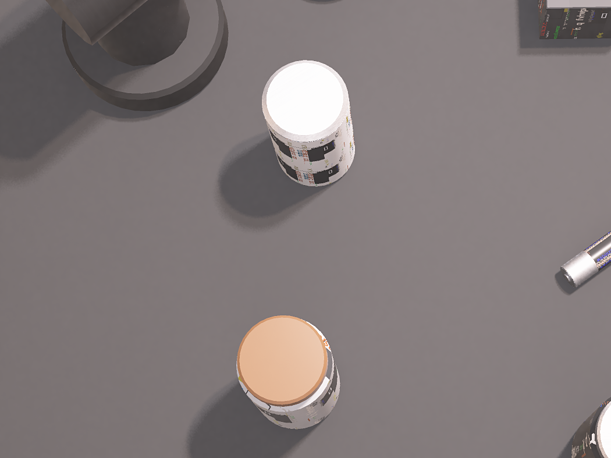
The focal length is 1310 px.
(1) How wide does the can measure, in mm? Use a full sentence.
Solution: The can has a width of 63 millimetres.
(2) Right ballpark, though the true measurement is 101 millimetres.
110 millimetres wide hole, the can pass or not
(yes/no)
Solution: yes
